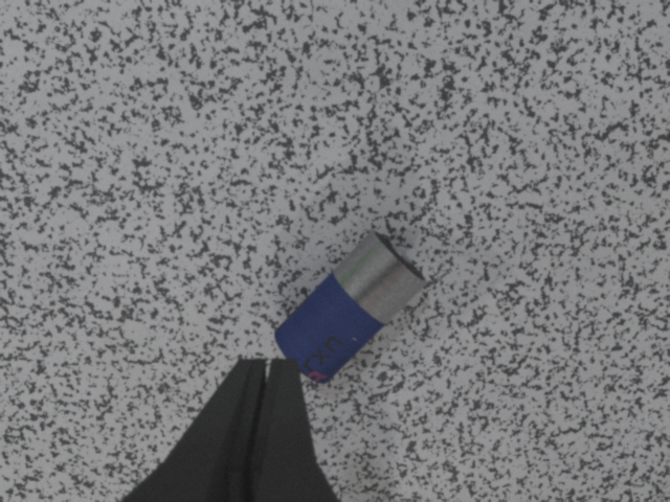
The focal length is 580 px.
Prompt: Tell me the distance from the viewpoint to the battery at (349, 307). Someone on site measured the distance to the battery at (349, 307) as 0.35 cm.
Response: Roughly 18.8 cm. The 0.35 cm figure must have the wrong number or unit.

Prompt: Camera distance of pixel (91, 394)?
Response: about 22 cm

